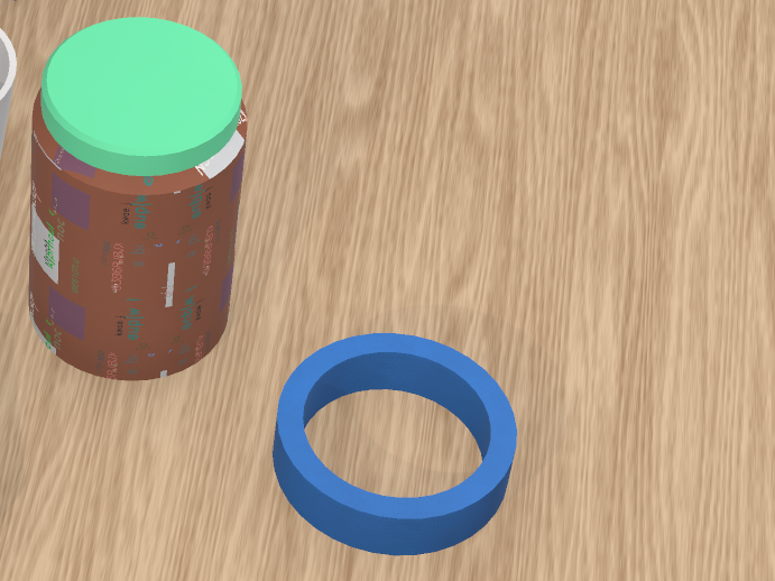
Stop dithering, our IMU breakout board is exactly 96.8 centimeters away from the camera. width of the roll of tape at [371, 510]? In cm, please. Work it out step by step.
Distance ≈ 109.2 cm
Edges: (275, 429), (513, 459)
Size in the image = sqrt((513 - 275)^2 + (459 - 429)^2) = 240 px
Focal length ≈ 2720 px
Actual size = distance * size in the image / focal length = 109.2 * 240 / 2720 = 9.6 cm
